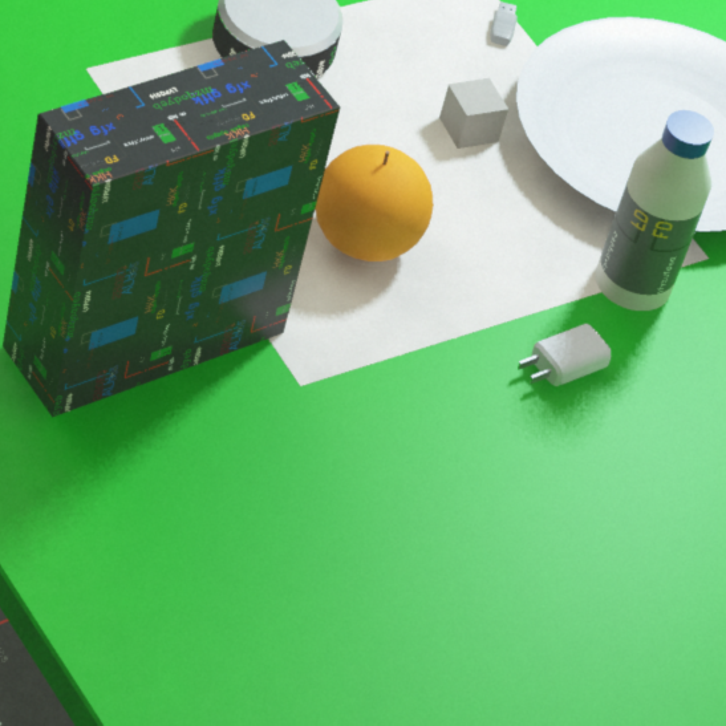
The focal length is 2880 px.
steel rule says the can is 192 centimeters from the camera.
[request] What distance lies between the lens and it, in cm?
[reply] 192
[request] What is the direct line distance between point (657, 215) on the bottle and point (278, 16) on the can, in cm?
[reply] 31
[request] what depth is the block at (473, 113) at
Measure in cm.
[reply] 190
